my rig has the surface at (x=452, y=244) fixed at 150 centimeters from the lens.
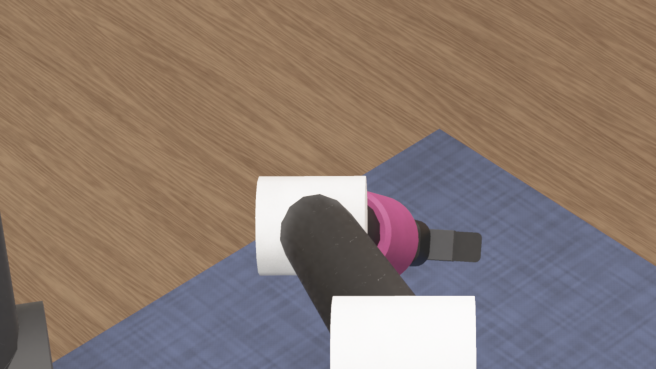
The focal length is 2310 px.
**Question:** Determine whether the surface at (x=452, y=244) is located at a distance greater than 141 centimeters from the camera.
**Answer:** Yep.

